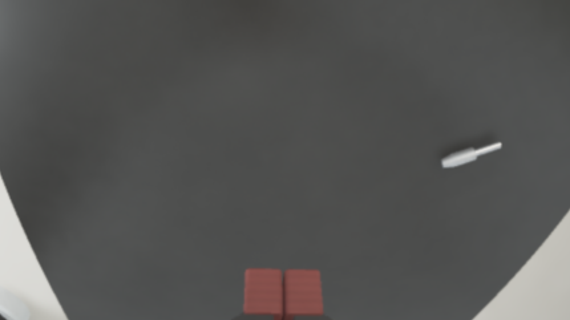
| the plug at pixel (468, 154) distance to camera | 21 cm |
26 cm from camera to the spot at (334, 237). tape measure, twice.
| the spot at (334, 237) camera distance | 26 cm |
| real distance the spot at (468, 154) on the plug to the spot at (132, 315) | 29 cm |
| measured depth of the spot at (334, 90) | 19 cm |
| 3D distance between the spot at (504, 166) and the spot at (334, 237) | 12 cm |
